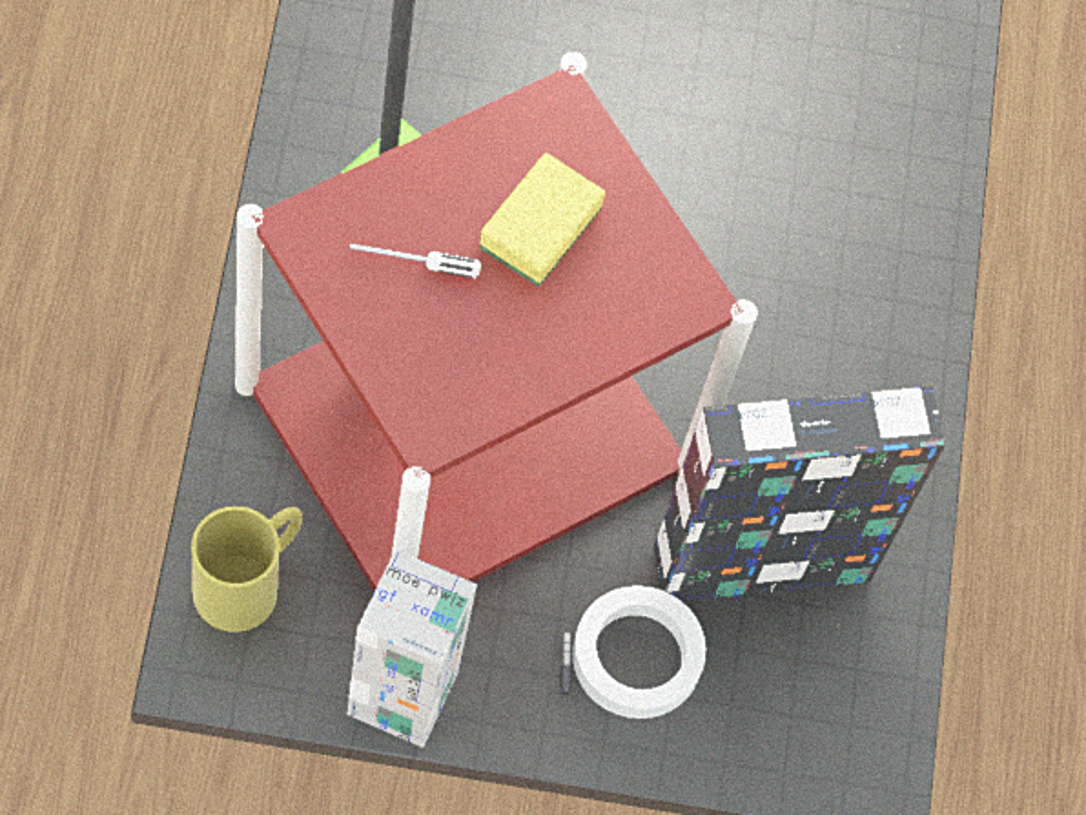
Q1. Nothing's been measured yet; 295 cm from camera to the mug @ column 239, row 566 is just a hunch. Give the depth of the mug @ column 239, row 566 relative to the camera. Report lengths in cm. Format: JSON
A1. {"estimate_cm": 244}

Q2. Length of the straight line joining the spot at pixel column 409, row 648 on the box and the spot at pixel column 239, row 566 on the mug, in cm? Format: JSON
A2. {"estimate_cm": 28}

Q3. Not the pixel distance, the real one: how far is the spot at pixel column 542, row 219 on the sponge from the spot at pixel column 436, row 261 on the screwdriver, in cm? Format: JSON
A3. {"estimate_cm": 9}

